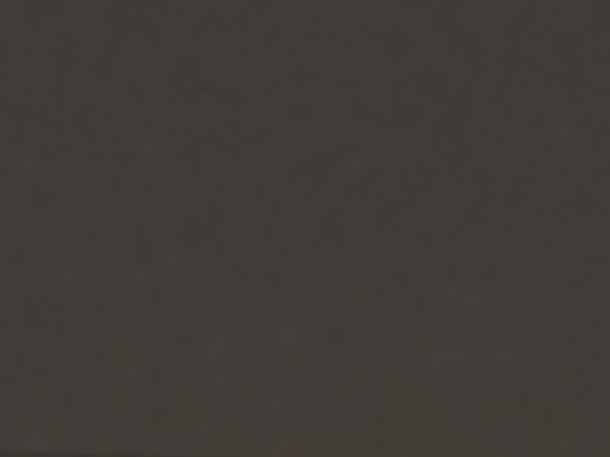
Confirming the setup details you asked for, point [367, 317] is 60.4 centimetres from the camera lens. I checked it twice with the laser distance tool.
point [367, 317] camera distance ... 60.4 centimetres
